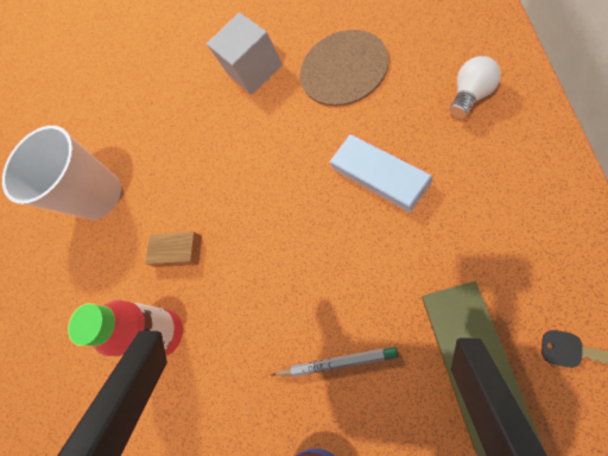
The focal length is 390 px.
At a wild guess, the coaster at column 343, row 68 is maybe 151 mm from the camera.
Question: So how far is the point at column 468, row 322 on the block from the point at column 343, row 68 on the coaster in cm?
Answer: 27.7 cm

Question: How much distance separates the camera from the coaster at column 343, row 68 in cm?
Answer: 40.2 cm

